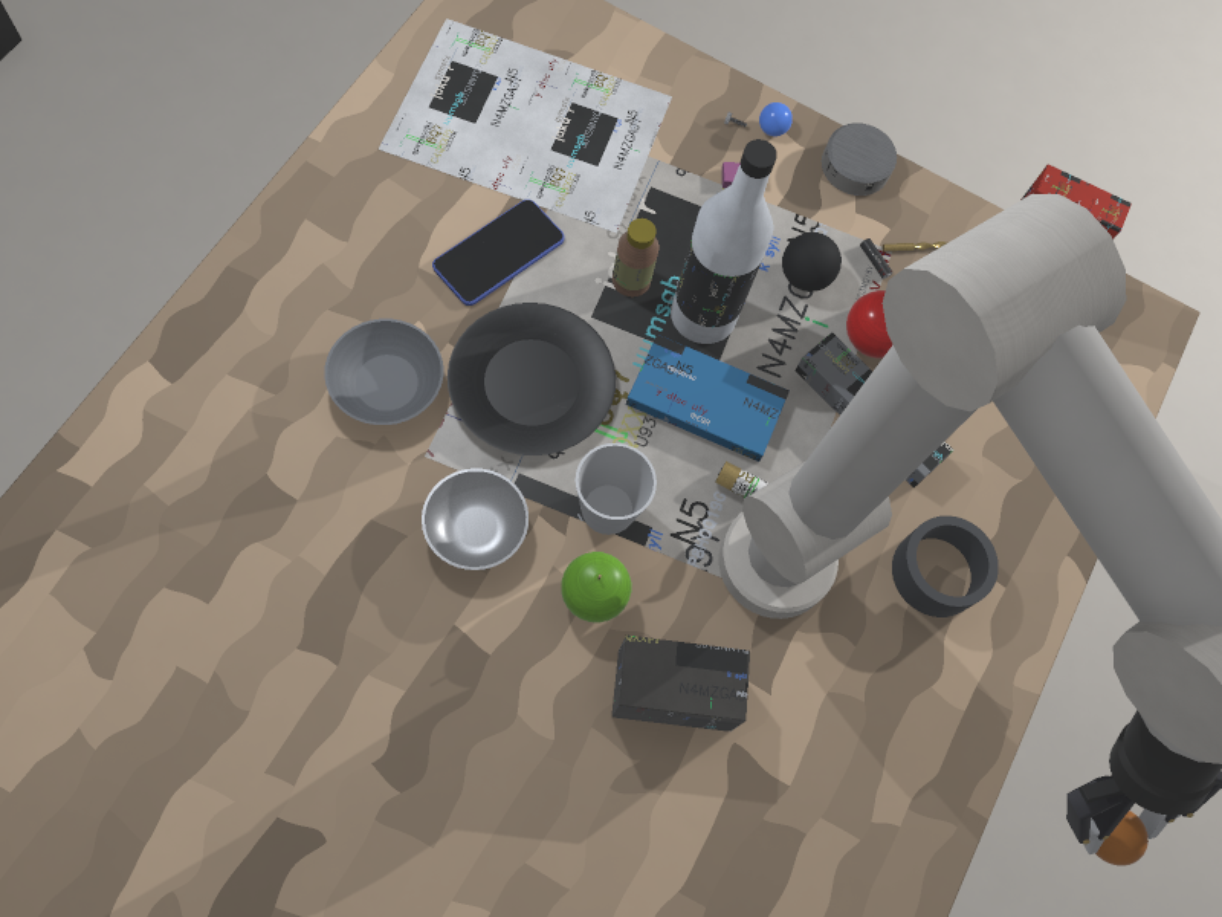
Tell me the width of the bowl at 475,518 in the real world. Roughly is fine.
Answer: ~0.11 metres
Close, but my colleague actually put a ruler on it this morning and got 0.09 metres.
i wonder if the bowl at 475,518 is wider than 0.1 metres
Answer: no
